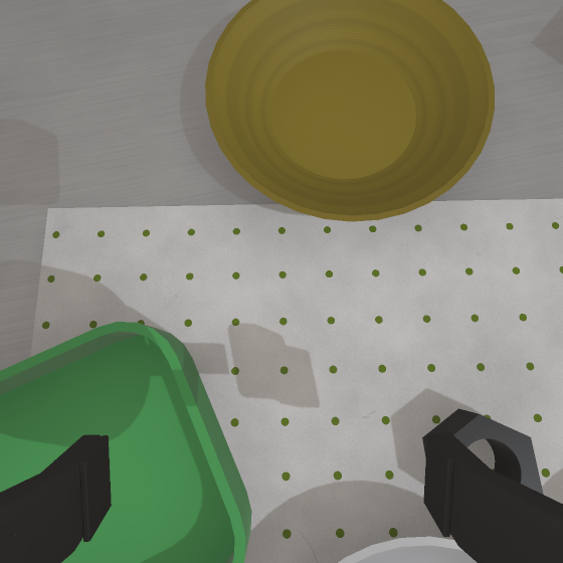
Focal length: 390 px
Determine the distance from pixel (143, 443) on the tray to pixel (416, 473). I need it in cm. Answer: 12.6
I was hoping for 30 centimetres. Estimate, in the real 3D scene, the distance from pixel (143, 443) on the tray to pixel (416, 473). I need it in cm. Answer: 12.6
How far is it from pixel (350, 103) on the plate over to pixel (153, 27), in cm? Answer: 12.9
